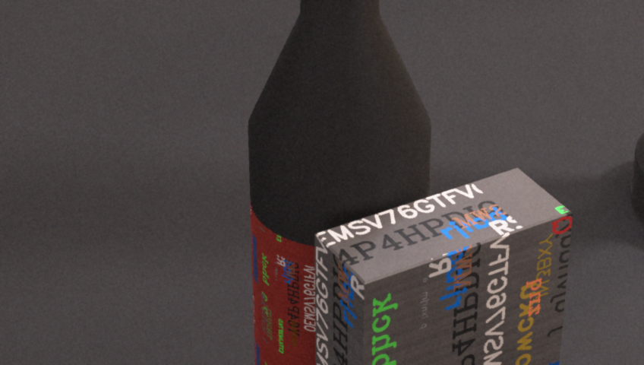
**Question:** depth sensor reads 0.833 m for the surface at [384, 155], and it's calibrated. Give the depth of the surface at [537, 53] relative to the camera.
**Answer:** 1.363 m

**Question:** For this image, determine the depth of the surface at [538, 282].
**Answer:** 0.851 m

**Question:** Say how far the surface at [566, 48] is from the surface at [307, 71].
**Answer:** 0.58 m

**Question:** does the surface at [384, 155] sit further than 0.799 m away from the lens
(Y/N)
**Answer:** Y

